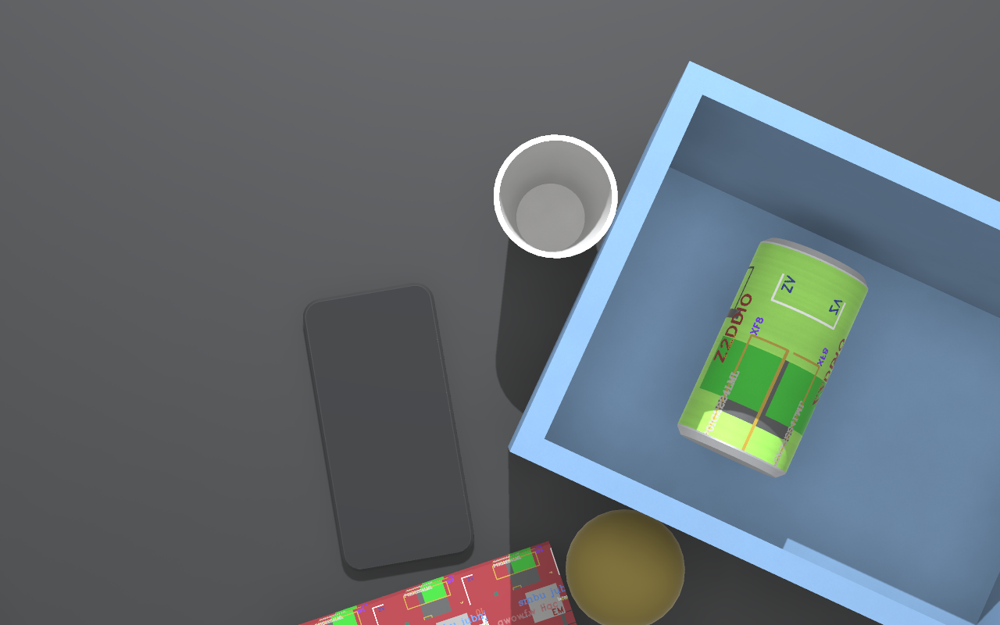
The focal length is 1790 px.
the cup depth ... 104.9cm
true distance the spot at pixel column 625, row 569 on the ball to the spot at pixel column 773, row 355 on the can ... 14.1cm
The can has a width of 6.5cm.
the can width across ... 6.5cm
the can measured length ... 12.3cm
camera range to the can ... 97.5cm
